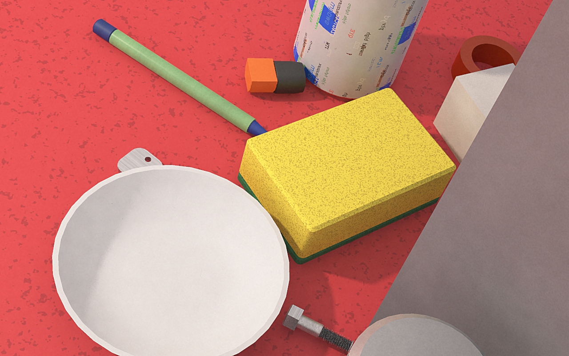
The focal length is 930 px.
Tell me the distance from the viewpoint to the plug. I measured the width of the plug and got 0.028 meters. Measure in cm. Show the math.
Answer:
Real size ≈ 2.8 cm (your figure)
Opposite edges: (274, 93), (276, 61)
Size in pixels = √((276 - 274)² + (93 - 61)²) = 32 px
Distance from the camera = focal length · real size / size in pixels = 930 · 2.8 / 32 = 81.4 cm
